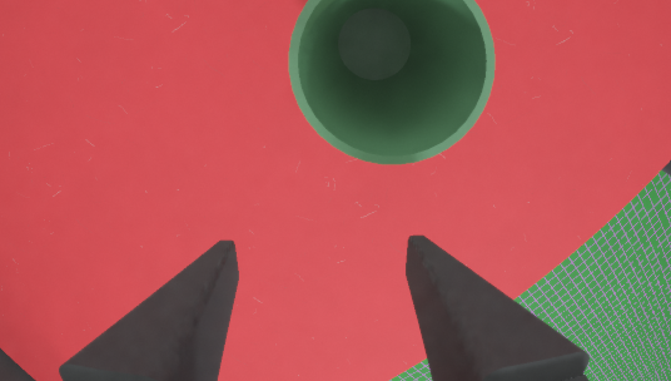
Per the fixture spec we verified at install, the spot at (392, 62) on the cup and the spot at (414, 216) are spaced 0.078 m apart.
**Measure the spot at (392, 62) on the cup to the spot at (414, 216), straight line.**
0.078 m

